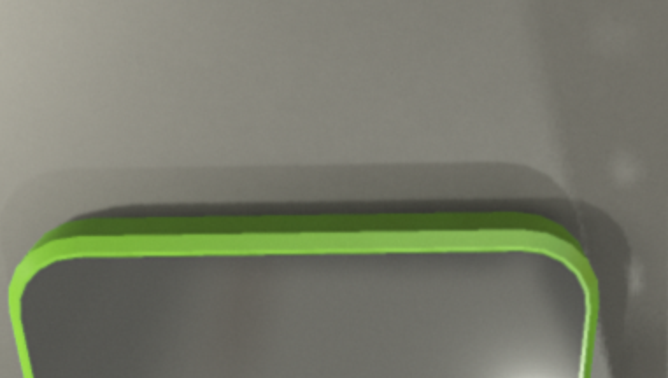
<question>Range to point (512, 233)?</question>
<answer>10.2 centimetres</answer>
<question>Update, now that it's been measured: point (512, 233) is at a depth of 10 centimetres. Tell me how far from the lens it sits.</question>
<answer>10 centimetres</answer>
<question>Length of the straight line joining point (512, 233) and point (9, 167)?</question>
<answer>6.2 centimetres</answer>
